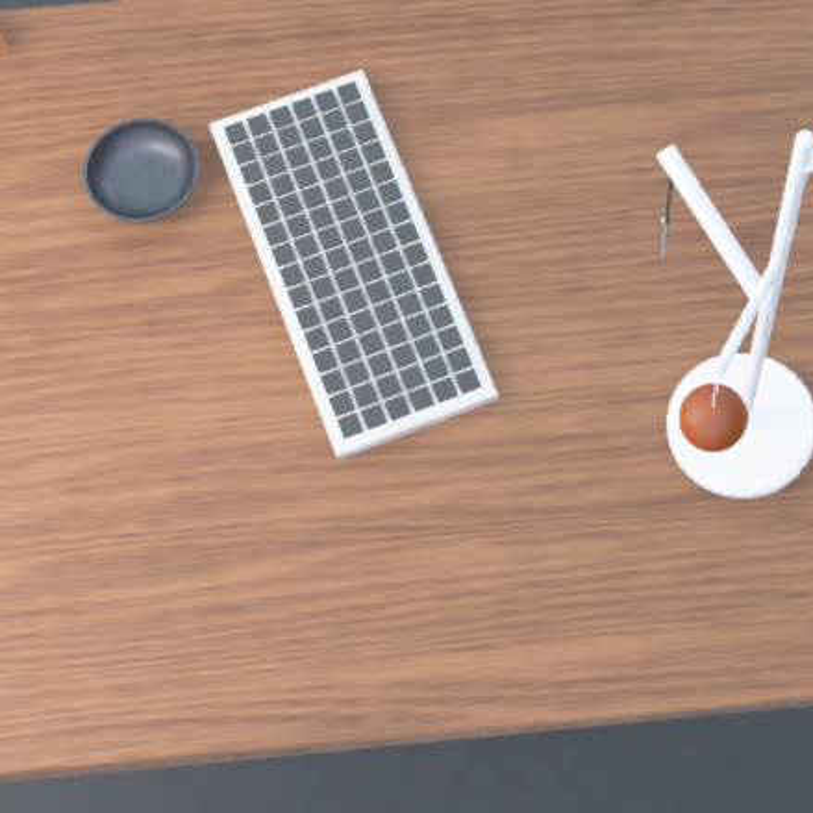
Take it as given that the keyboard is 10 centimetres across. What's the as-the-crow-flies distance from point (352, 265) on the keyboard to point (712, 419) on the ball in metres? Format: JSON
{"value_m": 0.348}

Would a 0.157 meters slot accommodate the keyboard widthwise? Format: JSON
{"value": true}

